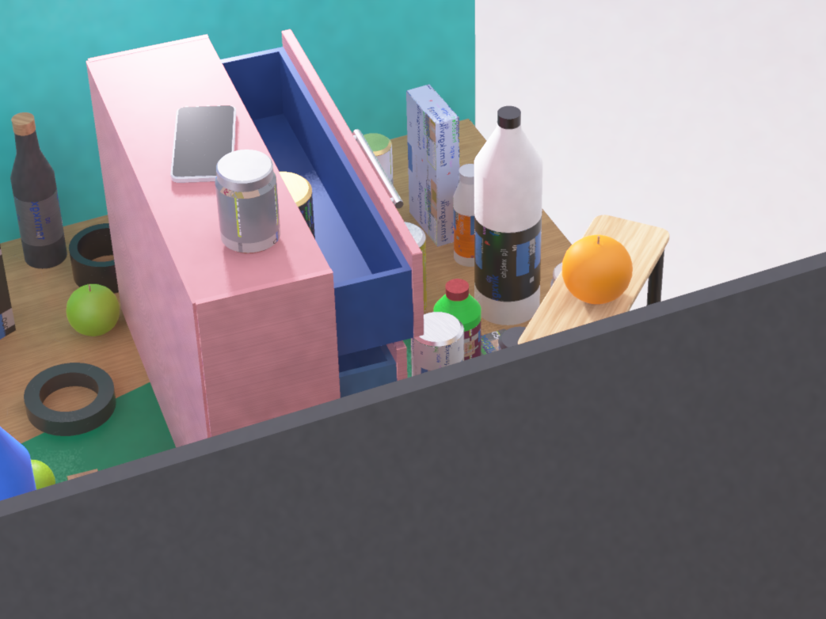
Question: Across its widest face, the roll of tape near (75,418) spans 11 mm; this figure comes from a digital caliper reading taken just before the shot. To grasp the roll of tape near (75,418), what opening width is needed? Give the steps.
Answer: 11 mm can't be right, so I'll go by the picture.
Distance ≈ 270.0 cm
Edge pixels: (25, 406), (114, 392)
Apparent size = √((114 - 25)² + (406 - 392)²) = 90 px
Focal length ≈ 2120 px
Physical size = distance · apparent size / focal length = 270.0 · 90 / 2120 = 11.5 cm
